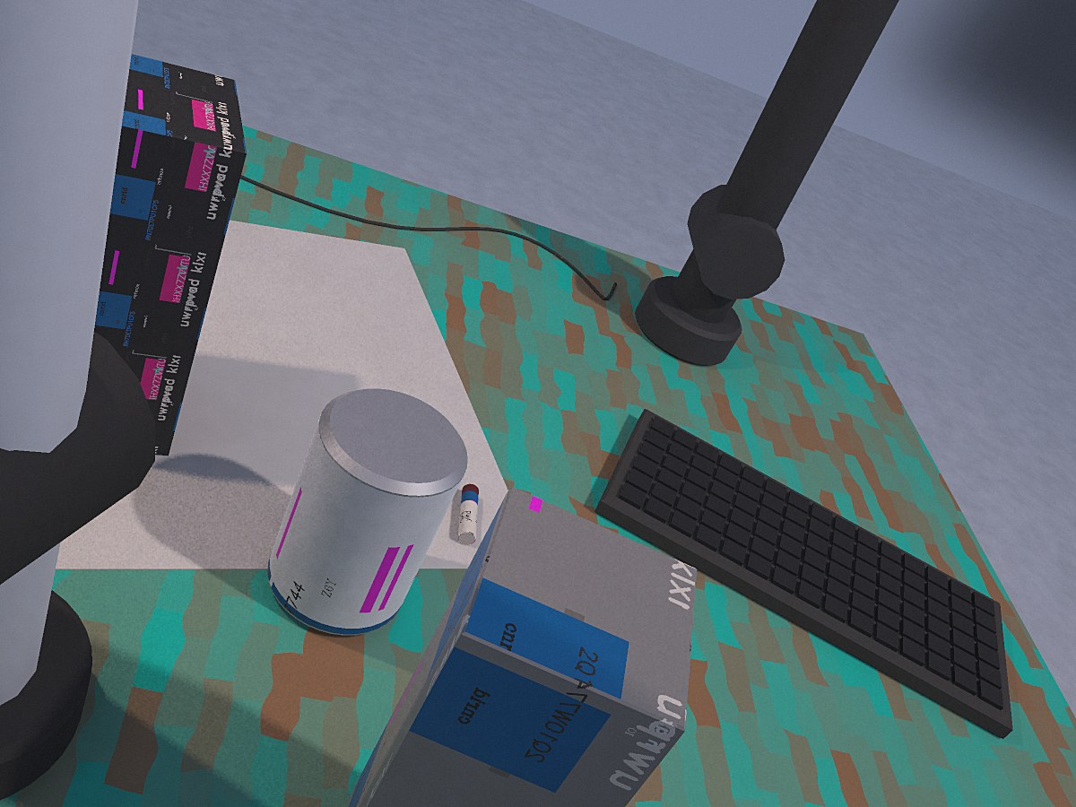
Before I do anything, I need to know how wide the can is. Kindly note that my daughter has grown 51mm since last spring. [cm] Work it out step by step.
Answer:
Depth ≈ 50.7 cm
Edge pixels: (295, 487), (433, 538)
Span in pixels = √((433 - 295)² + (538 - 487)²) = 147 px
Focal length ≈ 1050 px
True span = depth × span in pixels / focal length = 50.7 × 147 / 1050 = 7.1 cm
